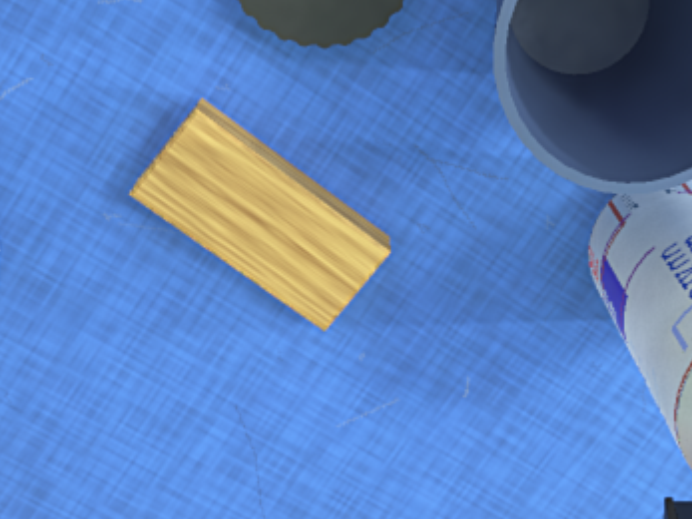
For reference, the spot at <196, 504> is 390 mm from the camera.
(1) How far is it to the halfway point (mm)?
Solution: 195
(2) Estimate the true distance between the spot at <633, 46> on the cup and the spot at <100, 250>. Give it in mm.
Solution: 154
